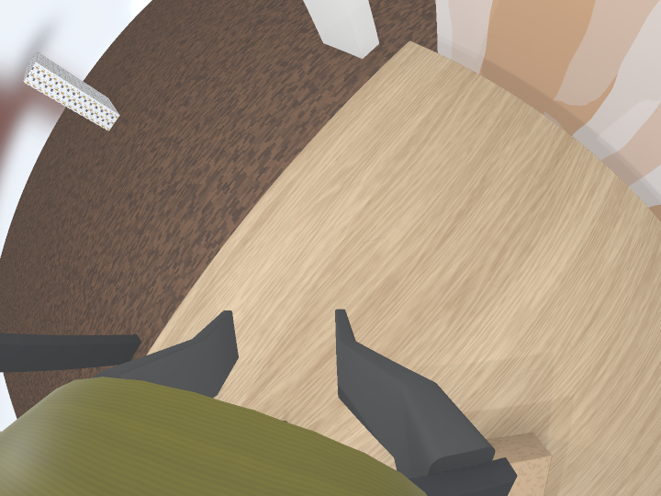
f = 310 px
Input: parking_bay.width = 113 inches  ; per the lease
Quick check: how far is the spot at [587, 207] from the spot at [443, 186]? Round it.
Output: 6 inches
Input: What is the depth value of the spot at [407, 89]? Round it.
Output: 12 inches
